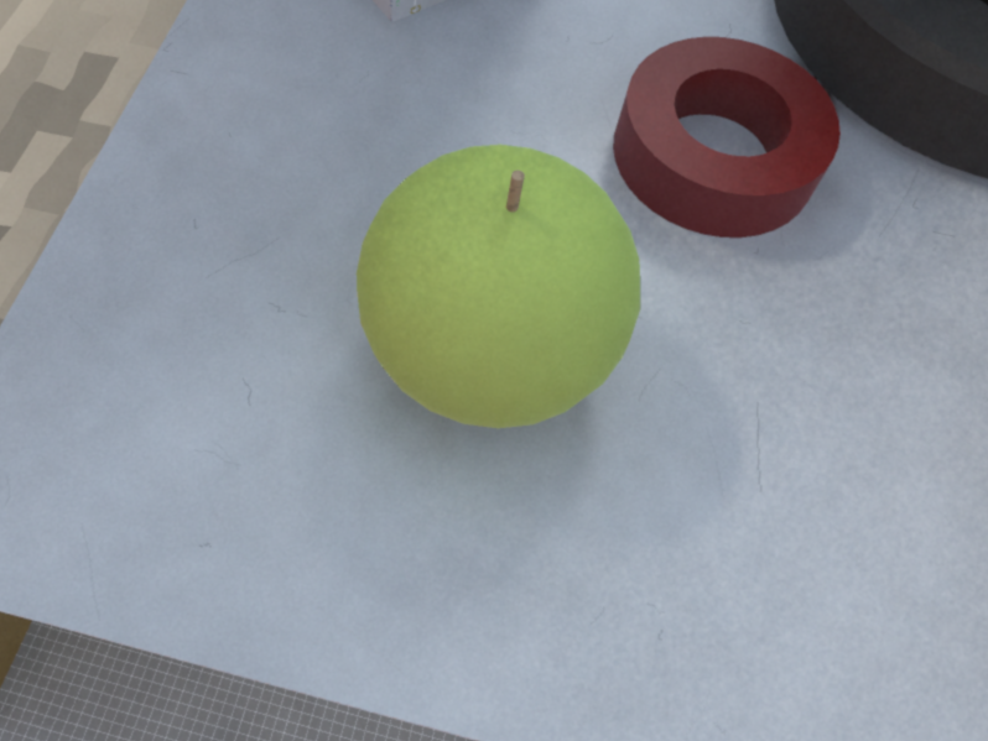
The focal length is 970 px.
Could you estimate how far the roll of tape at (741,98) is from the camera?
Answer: Roughly 28 centimetres.
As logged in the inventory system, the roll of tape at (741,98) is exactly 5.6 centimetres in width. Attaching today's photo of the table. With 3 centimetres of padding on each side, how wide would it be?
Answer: That would be 11.6 centimetres.
